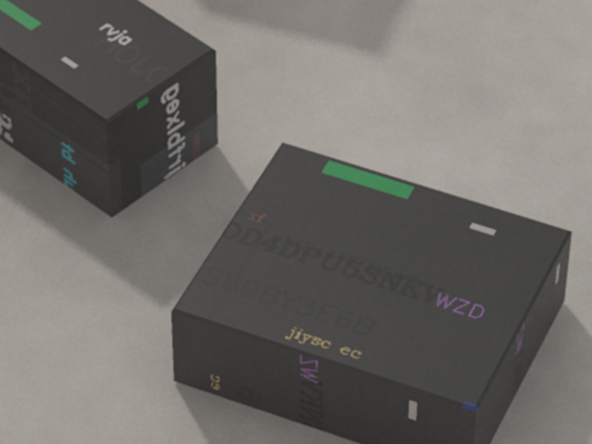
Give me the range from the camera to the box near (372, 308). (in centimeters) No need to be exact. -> 72 centimeters or so.
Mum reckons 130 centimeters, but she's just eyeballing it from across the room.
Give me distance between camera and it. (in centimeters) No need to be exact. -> Approximately 72 centimeters.
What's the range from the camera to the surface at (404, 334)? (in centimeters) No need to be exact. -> The surface at (404, 334) sits about 71 centimeters away.
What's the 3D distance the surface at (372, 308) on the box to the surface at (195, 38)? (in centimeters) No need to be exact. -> I get 11 centimeters.
